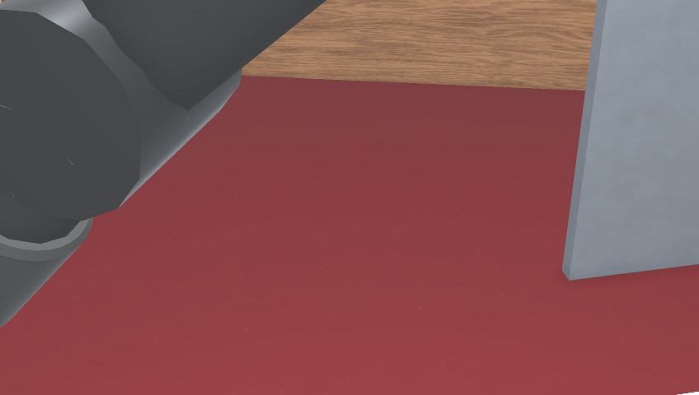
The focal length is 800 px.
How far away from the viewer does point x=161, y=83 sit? About 0.256 m.
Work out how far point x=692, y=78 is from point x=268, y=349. About 1.096 m.
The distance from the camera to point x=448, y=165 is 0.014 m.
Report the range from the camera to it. I think there's been a mix-up: it looks like 2.488 m, not 0.014 m.
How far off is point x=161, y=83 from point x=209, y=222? About 2.013 m.
